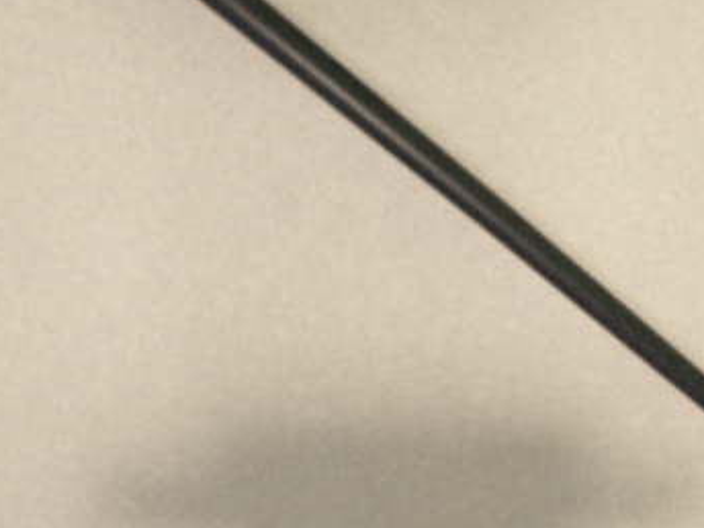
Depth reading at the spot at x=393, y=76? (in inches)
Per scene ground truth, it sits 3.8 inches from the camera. 3.8
